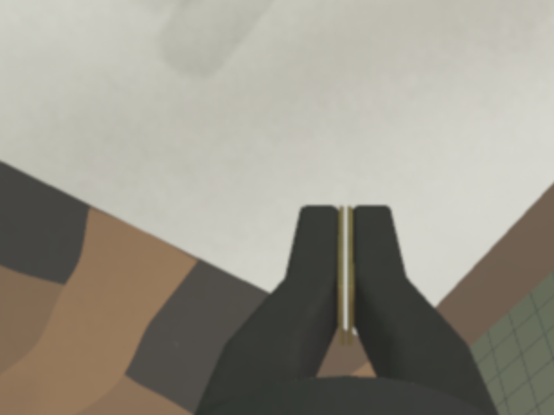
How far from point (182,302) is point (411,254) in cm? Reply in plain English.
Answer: Around 12 cm.
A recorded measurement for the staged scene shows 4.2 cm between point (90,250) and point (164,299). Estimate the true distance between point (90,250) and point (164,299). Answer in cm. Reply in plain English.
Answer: 4.2 cm
